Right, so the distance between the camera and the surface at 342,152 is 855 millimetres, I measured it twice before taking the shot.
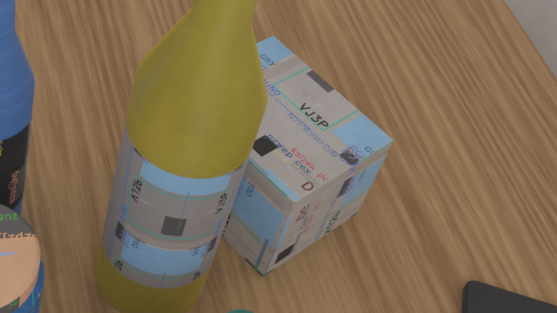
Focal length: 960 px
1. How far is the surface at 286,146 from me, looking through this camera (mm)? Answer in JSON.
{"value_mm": 842}
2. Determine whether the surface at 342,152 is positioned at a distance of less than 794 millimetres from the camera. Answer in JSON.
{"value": false}
